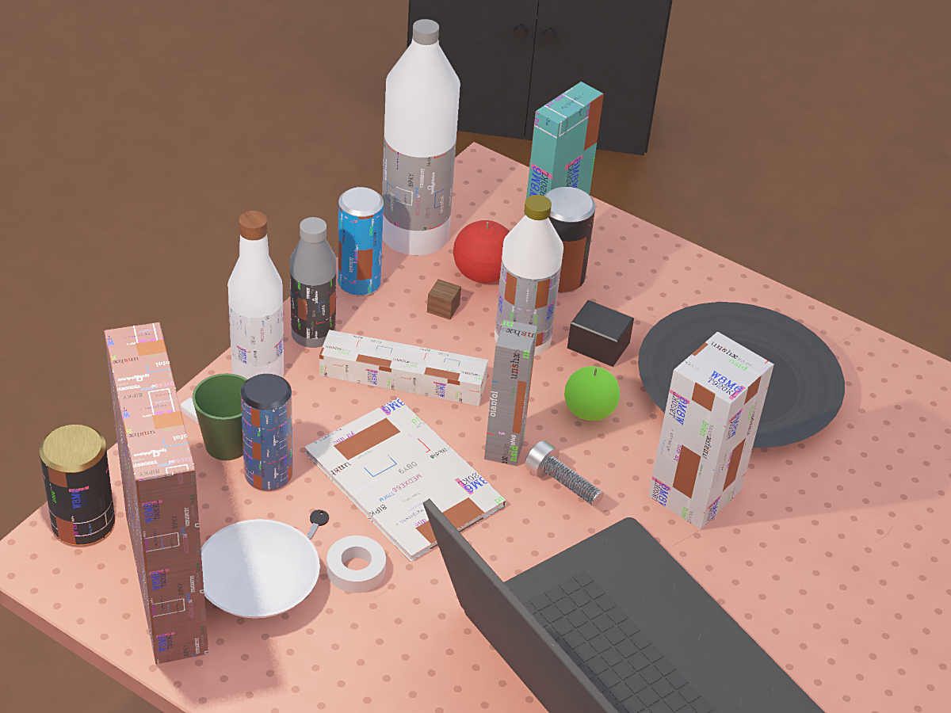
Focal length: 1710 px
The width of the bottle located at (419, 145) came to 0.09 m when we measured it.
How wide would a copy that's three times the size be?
Going by the figure you gave, it's 0.27 m.
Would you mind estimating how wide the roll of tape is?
0.06 m
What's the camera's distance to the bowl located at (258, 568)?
The camera is 1.87 m from the bowl located at (258, 568).
